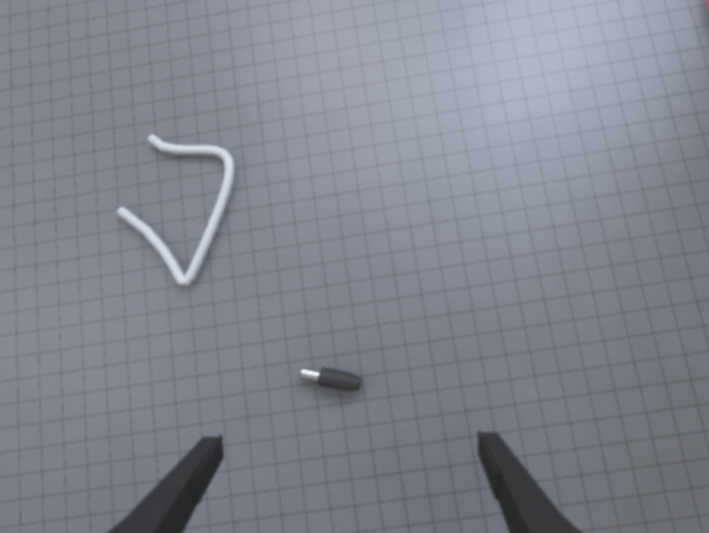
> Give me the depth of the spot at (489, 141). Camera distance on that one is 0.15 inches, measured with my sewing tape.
Roughly 10.5 inches. The 0.15 inches figure must have the wrong number or unit.
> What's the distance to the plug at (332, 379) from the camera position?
9.5 inches
